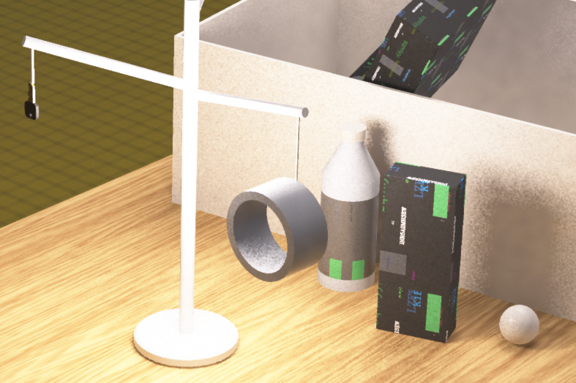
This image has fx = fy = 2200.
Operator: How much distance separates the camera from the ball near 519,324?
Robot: 2.37 meters
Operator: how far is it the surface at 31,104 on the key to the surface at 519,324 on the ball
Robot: 0.58 meters
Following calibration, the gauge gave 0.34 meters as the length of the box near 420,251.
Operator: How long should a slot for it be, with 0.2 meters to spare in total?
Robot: 0.54 meters
